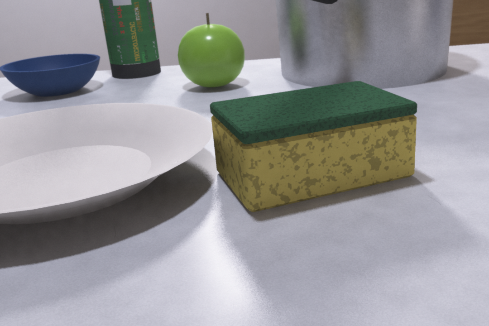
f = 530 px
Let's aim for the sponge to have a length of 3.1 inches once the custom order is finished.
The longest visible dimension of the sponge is 4.2 inches.
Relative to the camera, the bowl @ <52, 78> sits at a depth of 18.5 inches.
